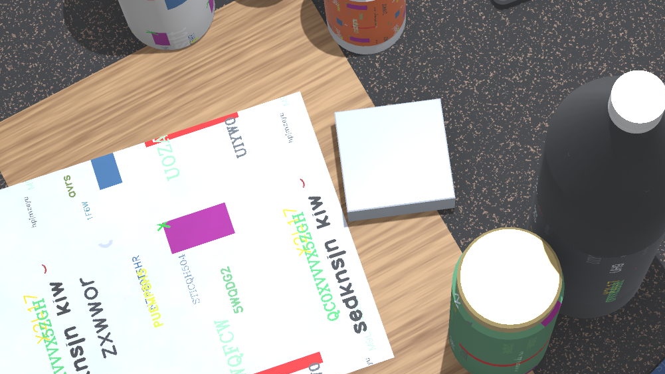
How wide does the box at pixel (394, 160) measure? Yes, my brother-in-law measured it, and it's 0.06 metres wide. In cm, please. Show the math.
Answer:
Physical size ~ 6.0 cm (your figure)
There's nothing to calculate: the width is 6.0 cm.
